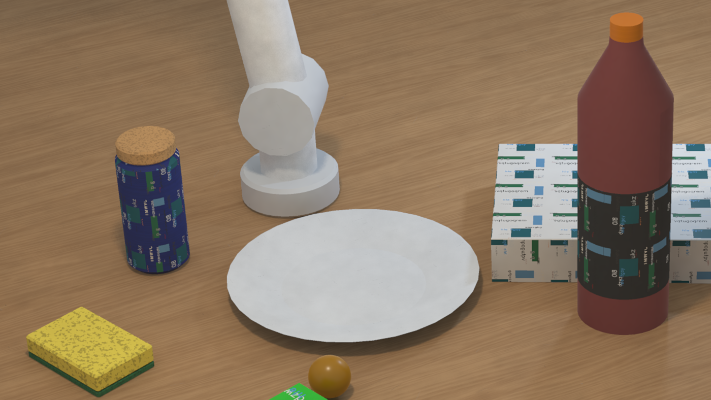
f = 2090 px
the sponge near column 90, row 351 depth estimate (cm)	197
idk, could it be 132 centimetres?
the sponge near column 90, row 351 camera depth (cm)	197
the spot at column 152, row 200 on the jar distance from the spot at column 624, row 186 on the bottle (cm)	48
